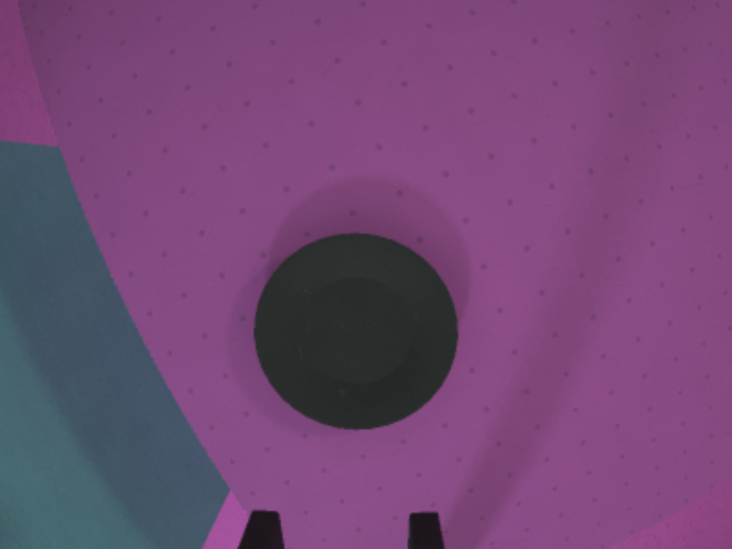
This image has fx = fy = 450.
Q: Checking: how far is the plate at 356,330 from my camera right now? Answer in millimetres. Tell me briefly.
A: Along the camera's viewing axis, the plate at 356,330 is 346 mm out.
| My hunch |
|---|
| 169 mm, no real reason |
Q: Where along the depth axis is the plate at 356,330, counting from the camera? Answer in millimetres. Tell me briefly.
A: The camera sees the plate at 356,330 at a depth of 346 mm.
